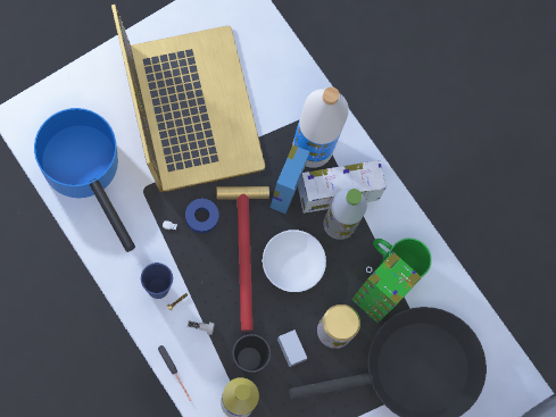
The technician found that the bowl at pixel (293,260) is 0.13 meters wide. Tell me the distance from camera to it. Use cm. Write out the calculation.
Real span ≈ 13.0 cm (as stated)
Opposite edges: (263, 260), (325, 260)
Span in pixels = 325 - 263 = 62 px
Focal length ≈ 1090 px
Distance from the camera = focal length · real span / span in pixels = 1090 · 13.0 / 62 = 228.5 cm
